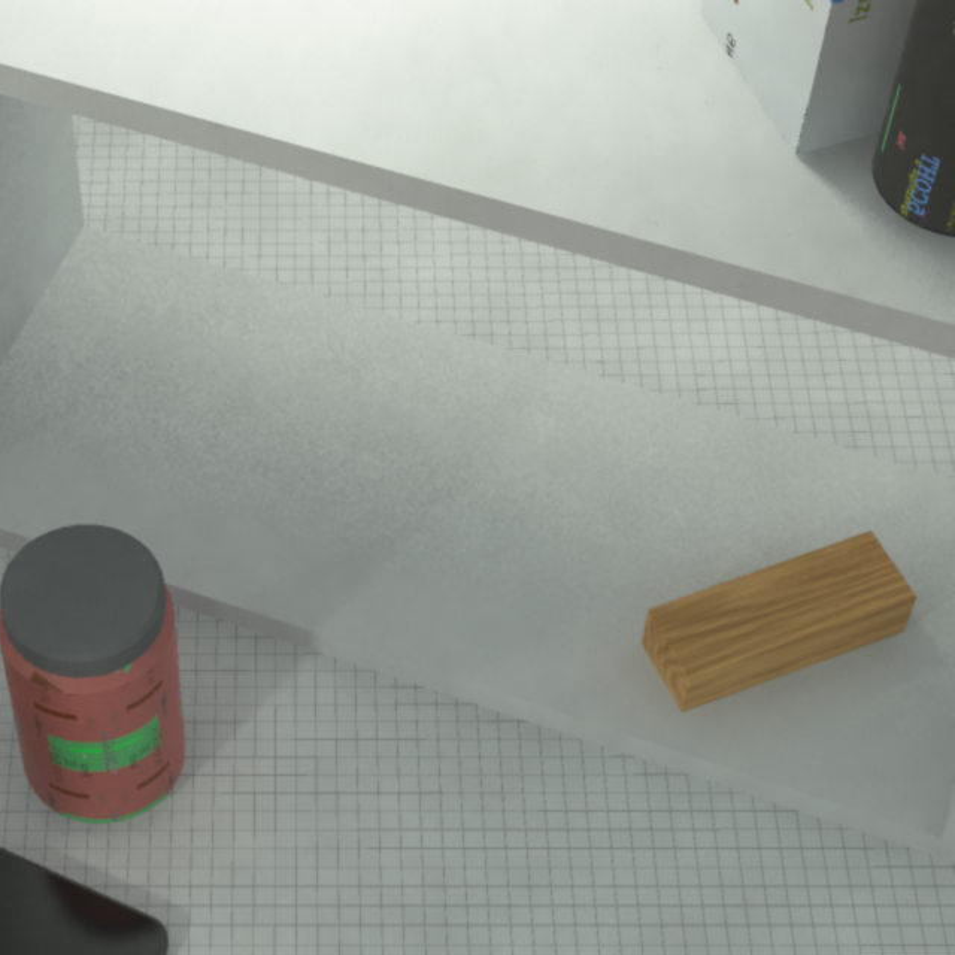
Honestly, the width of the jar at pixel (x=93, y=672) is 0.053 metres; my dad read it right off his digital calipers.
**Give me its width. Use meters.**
0.053

